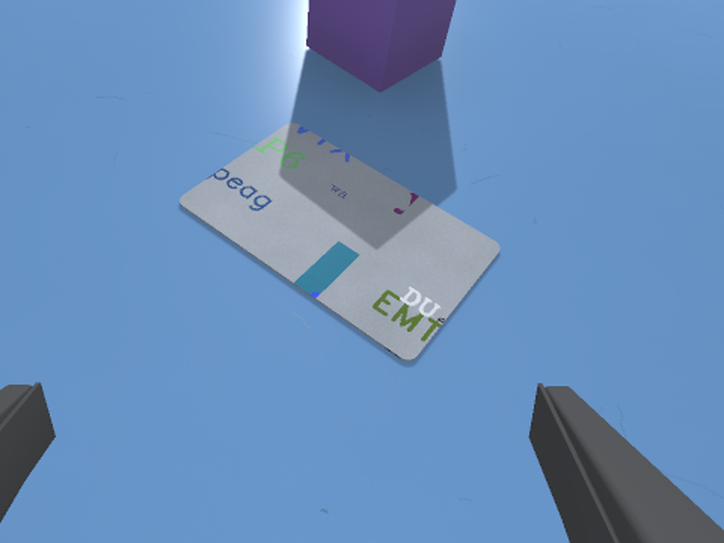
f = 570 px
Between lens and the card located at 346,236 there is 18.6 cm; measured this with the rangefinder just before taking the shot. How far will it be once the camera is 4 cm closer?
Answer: 14.6 cm
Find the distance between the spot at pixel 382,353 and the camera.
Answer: 16.2 cm
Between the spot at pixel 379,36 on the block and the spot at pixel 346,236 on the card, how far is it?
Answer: 8.7 cm
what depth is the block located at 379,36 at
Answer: 22.1 cm
